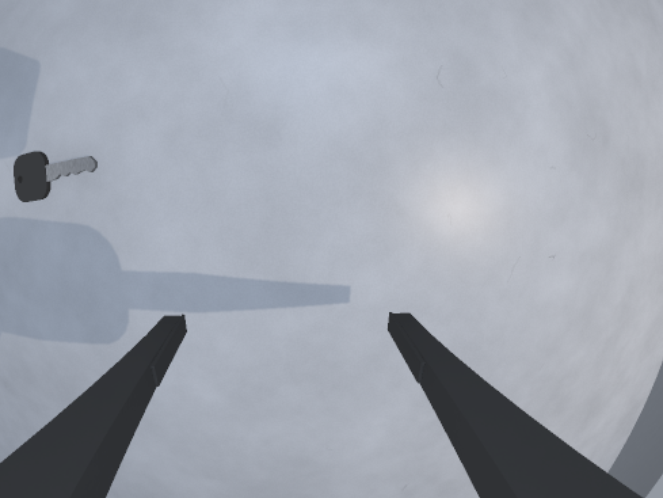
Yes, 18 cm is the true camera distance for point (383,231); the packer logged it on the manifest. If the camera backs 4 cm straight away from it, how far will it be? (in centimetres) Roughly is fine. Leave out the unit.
22

